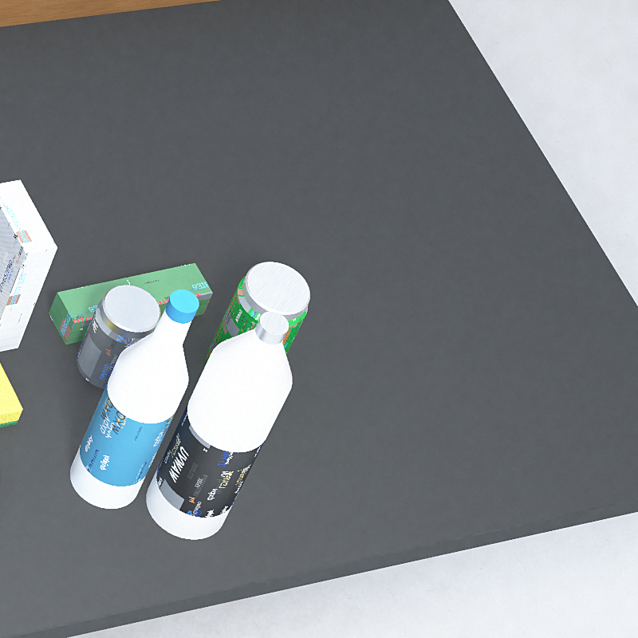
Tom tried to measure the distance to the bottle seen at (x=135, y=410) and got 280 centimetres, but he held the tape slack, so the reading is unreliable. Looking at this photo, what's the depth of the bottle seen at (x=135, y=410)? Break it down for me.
True size ≈ 7.5 cm
Endpoints: (107, 382), (174, 413)
Size in pixels = sqrt((174 - 107)^2 + (413 - 382)^2) = 74 px
Focal length ≈ 3160 px
Distance from the camera = focal length * true size / size in pixels = 3160 * 7.5 / 74 = 320.3 cm
